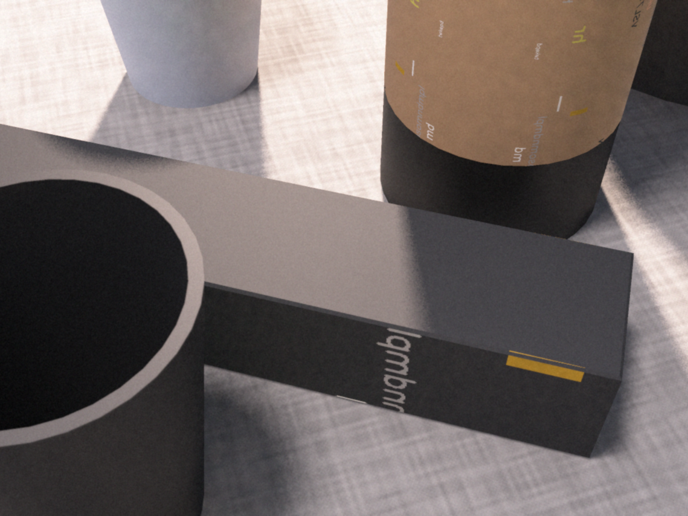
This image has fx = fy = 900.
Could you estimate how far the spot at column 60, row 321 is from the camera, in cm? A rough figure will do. 21
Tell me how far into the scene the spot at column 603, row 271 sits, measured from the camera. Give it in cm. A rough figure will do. 23
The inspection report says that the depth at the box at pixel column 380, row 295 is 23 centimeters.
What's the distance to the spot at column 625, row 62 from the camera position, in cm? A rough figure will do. 25
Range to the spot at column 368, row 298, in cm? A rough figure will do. 23
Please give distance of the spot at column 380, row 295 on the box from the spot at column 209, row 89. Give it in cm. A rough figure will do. 14
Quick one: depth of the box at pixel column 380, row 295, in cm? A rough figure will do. 23
